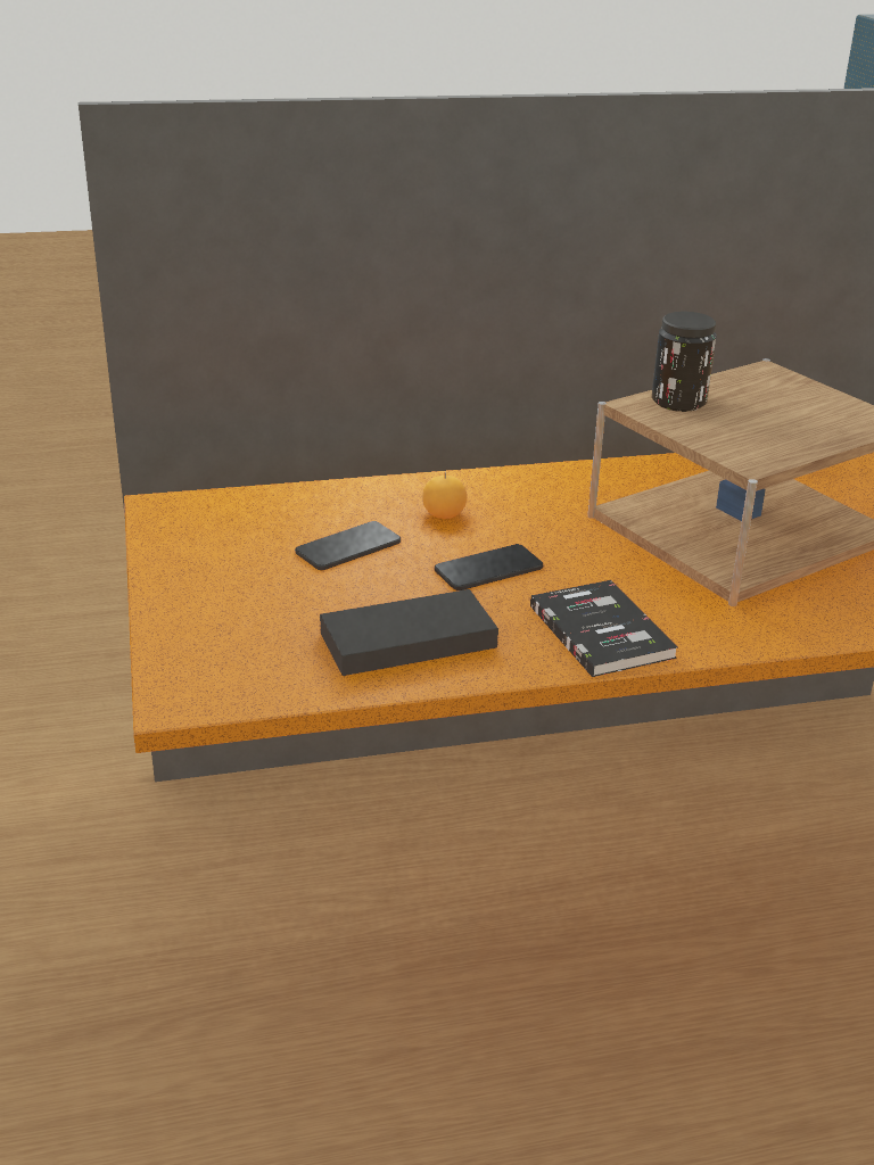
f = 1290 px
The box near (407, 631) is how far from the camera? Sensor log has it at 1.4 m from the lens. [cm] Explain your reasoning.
Distance = 140.0 cm (given)
No estimate is needed, so the answer is 140.0 cm.
